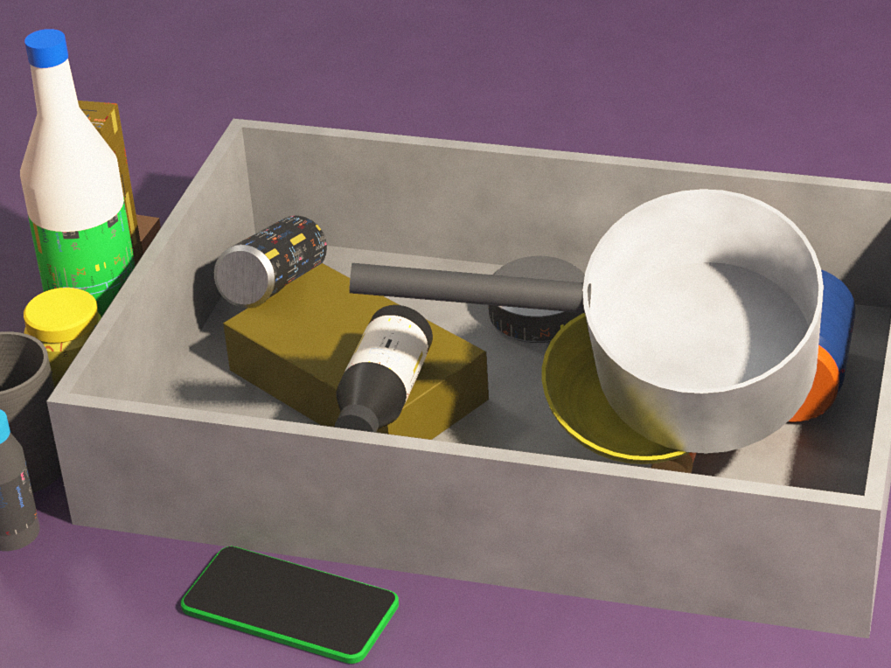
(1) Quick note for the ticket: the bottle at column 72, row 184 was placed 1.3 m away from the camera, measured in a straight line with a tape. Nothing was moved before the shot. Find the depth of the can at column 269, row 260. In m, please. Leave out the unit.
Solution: 1.37
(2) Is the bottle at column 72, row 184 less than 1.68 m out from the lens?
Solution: yes
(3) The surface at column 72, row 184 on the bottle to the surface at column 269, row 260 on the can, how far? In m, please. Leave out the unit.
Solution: 0.14
